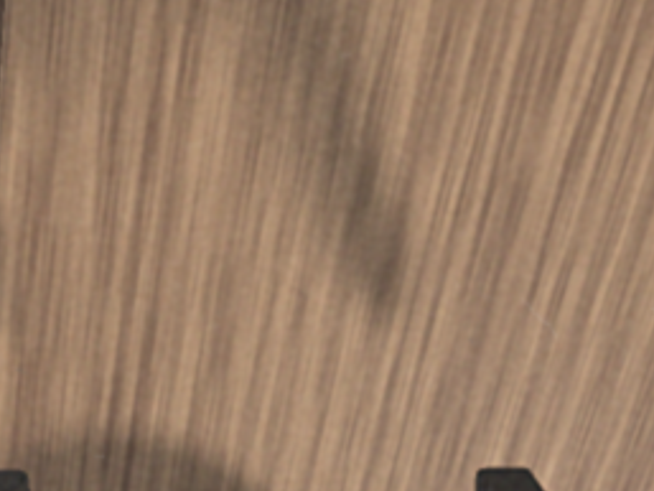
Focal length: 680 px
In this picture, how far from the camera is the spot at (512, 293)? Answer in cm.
13.8 cm
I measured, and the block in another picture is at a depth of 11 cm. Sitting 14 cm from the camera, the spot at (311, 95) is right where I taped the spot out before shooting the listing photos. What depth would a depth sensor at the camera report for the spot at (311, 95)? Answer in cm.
14 cm
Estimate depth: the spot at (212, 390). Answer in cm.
15.4 cm
